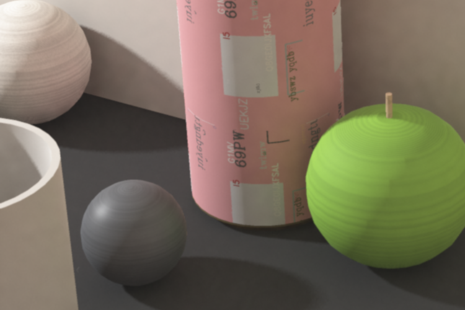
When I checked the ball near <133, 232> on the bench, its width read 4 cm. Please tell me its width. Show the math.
Real span ≈ 4.0 cm (your figure)
Answer: 4.0 cm
